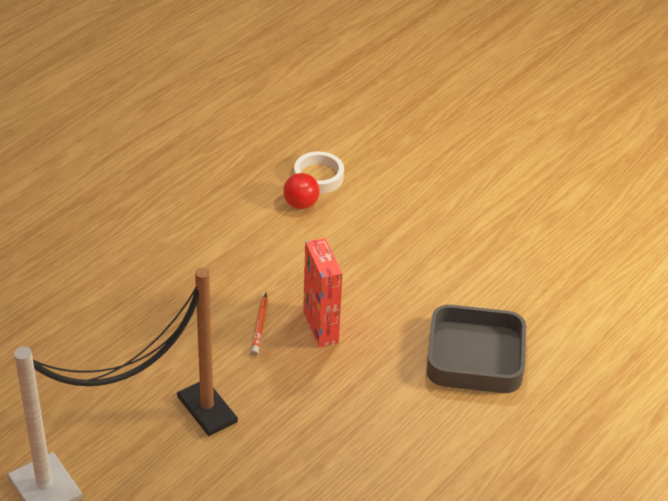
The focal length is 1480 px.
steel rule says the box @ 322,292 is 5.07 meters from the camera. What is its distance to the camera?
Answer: 5.07 meters
